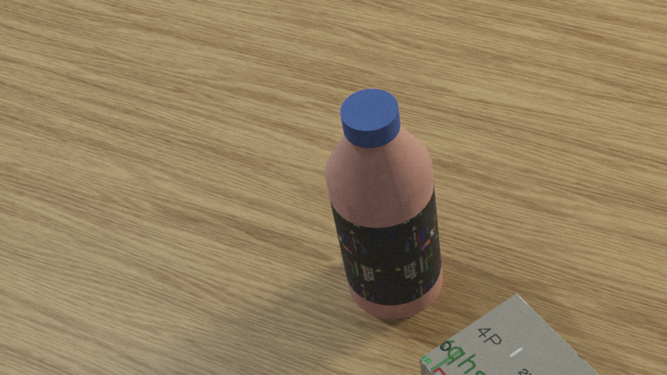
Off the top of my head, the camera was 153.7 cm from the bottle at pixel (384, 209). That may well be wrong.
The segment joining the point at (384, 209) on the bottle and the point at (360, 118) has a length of 5.2 cm.
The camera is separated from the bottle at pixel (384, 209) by 54.6 cm.
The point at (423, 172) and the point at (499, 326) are 9.2 cm apart.
